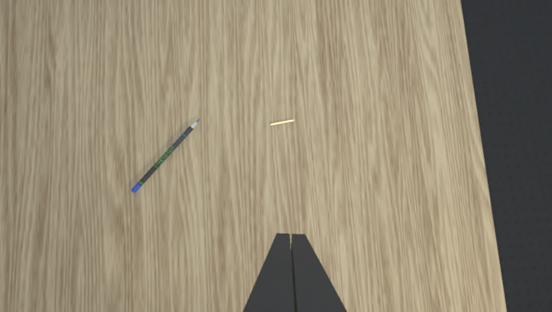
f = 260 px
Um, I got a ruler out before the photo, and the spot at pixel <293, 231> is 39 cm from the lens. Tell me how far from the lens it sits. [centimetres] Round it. The depth is 39 cm.
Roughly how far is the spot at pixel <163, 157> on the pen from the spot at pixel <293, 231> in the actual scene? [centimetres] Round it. 22 cm
